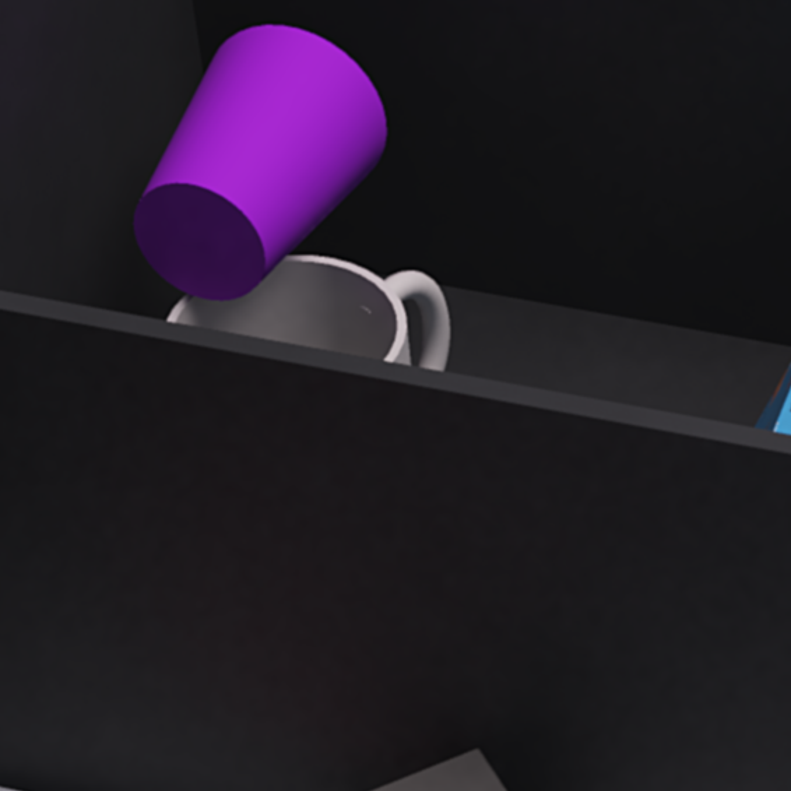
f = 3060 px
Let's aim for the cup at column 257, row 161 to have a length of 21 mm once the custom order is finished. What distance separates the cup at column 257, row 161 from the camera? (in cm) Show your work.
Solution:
Physical size ~ 10.3 cm
Edge pixels: (147, 257), (347, 57)
Apparent size = sqrt((347 - 147)**2 + (257 - 57)**2) = 283 px
Depth = focal length * physical size / apparent size = 3060 * 10.3 / 283 = 111.4 cm
